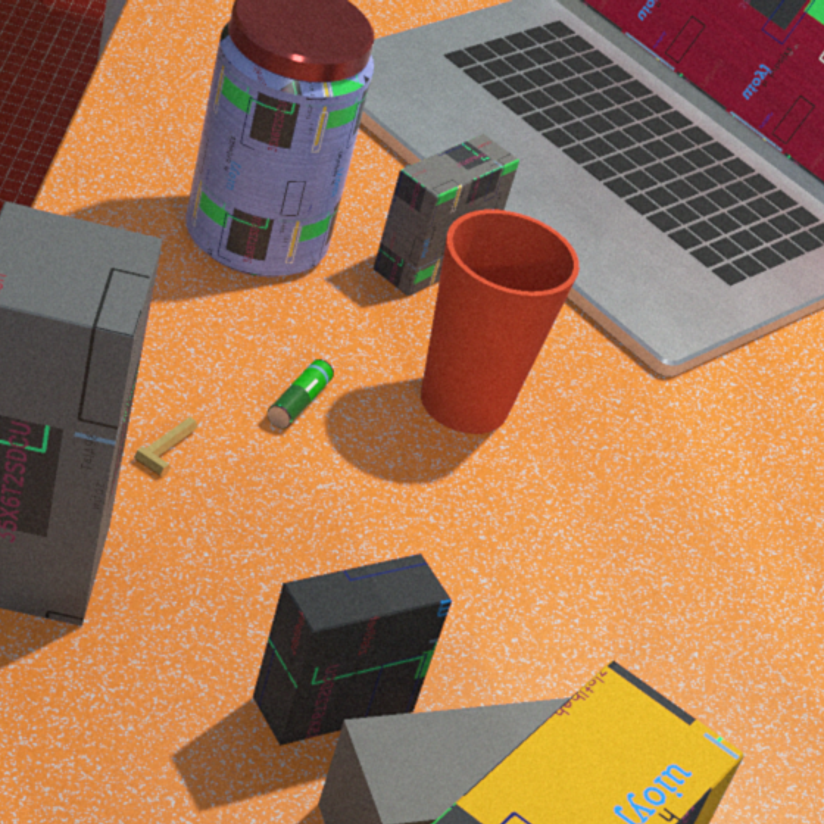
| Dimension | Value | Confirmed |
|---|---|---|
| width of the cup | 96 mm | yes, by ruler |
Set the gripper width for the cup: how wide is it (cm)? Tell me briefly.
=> The cup measures 9.6 cm across.
